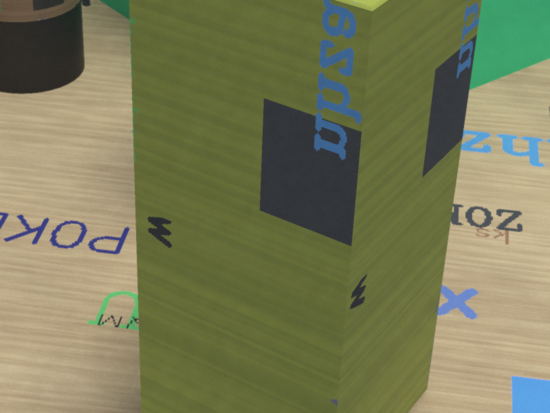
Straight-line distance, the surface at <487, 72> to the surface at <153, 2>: 34 cm.
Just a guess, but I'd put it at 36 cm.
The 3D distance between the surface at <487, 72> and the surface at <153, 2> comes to 34 cm.
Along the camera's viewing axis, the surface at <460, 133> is 40 cm out.
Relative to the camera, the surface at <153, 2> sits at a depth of 35 cm.
